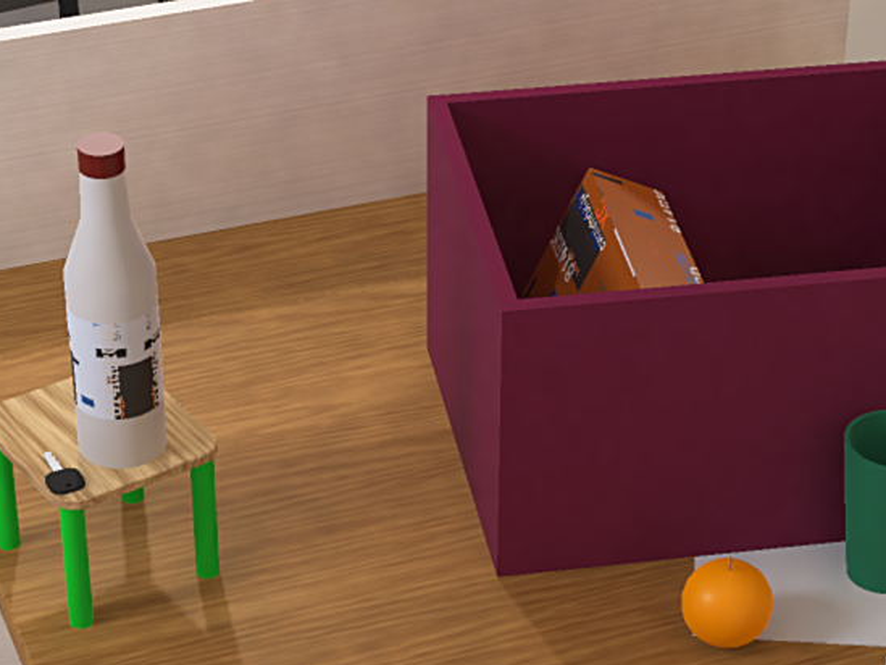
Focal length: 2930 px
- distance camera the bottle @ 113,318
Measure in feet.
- 6 feet.
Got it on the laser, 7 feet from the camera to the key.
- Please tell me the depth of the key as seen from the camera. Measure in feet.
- 7 feet.
